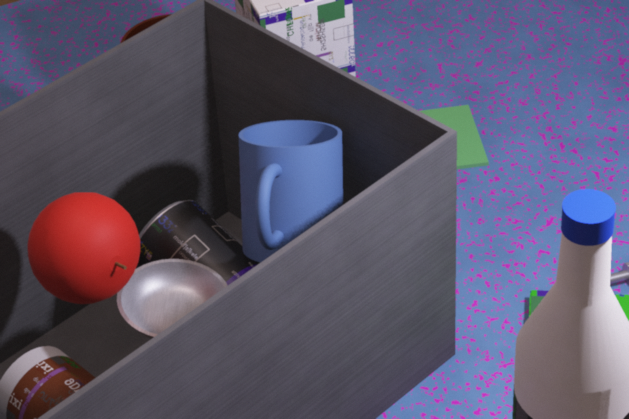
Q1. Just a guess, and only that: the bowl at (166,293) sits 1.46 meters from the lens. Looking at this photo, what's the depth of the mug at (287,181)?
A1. 1.13 meters

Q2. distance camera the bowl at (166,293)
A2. 1.16 meters

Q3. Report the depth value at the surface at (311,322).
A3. 1.07 meters

